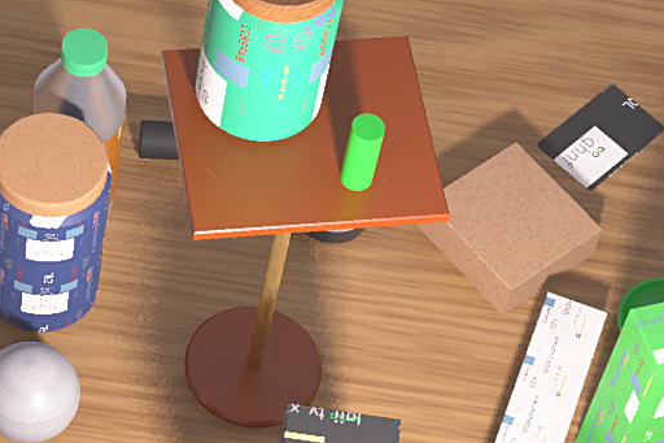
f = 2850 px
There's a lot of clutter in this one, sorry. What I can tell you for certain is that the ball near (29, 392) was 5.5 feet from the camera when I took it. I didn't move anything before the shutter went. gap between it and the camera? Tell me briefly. Based on your figure, 5.5 feet.
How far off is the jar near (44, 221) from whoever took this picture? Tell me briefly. 5.5 feet from the camera.
